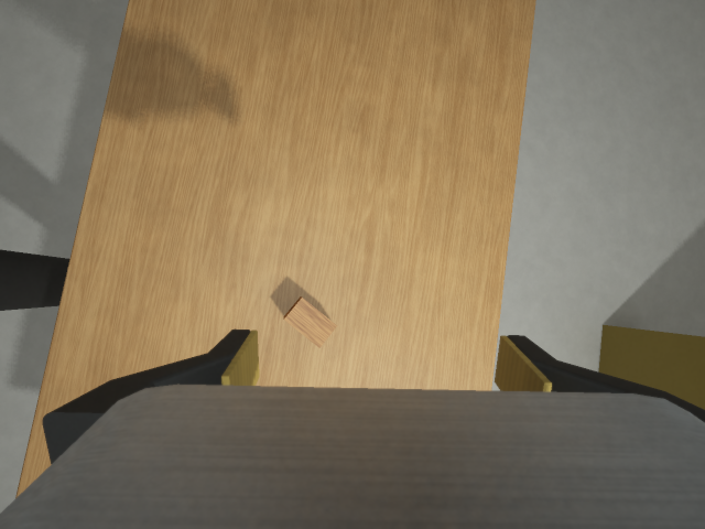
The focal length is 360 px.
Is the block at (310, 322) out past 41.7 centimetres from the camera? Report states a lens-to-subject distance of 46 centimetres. Yes.
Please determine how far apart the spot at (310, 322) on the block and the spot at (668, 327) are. 208.6 centimetres.
